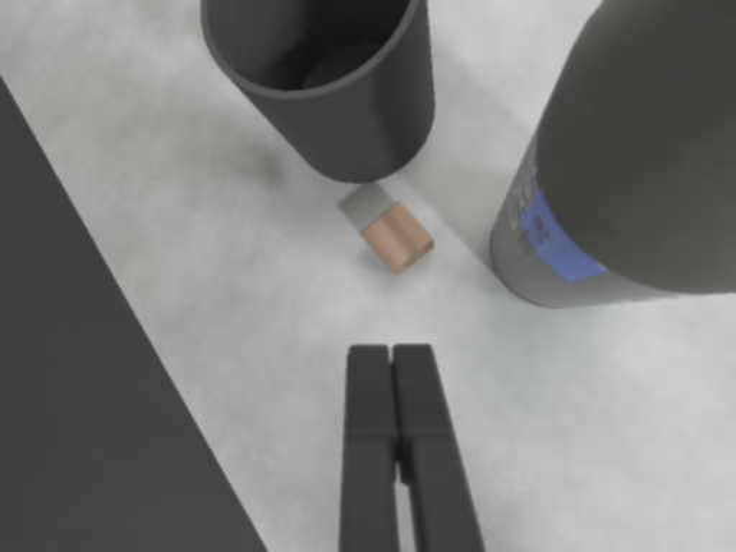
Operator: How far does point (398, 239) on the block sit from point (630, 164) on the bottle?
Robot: That's roughly 135 mm.
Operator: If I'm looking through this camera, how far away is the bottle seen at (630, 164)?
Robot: The depth is 61 mm.
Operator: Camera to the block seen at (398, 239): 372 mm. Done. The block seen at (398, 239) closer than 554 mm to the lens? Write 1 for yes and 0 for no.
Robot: 1
